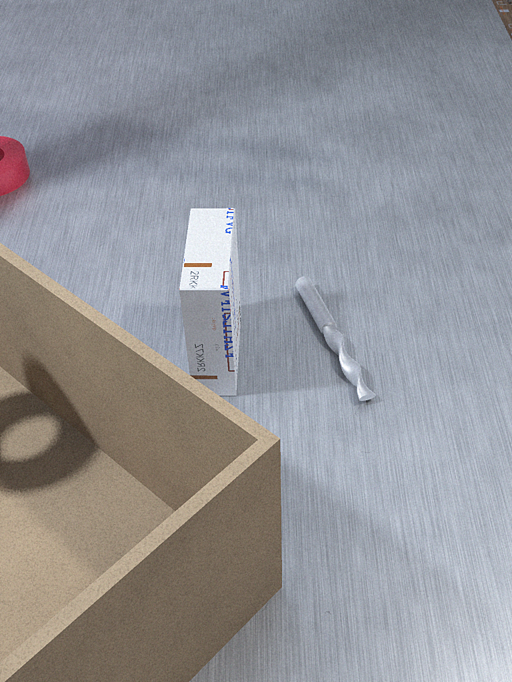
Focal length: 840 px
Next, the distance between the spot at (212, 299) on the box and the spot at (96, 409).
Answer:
8.7 cm
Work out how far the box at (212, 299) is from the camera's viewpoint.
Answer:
I'd say 46.1 cm.
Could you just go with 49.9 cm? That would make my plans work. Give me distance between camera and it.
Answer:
It's roughly 46.1 cm from the lens.
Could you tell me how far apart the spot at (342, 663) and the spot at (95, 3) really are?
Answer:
I get 79.7 cm.
